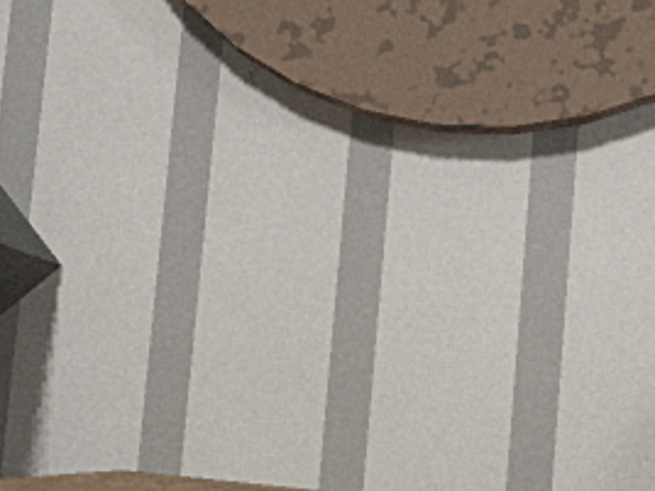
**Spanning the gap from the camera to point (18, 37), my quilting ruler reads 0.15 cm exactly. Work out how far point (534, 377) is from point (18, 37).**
~0.069m.

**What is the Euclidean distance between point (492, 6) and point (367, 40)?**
~0.014m.

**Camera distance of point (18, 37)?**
That 0.15 cm doesn't fit this picture. I'd estimate 0.151m.

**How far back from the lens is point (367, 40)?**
~0.14m.

